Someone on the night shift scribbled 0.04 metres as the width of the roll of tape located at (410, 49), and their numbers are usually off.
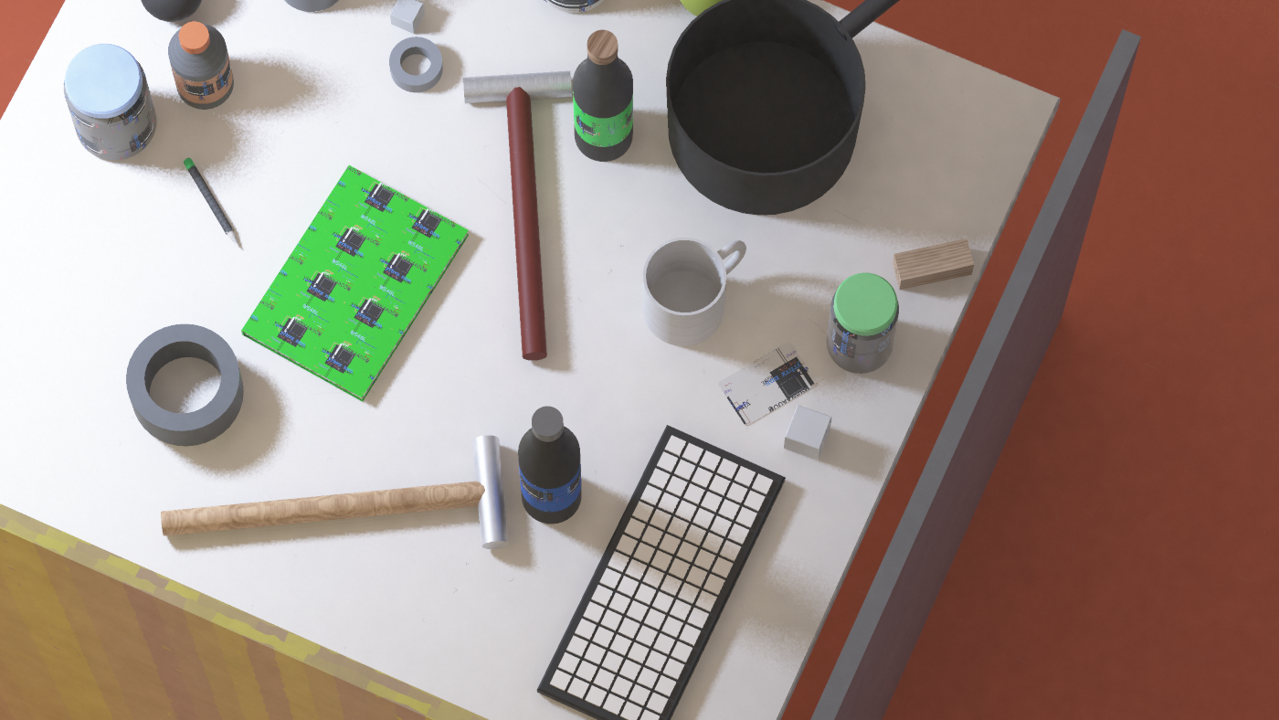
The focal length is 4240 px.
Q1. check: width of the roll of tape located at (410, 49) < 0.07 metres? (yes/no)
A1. Yes.

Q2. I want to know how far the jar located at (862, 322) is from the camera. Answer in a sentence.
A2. I'd say 4.14 metres.

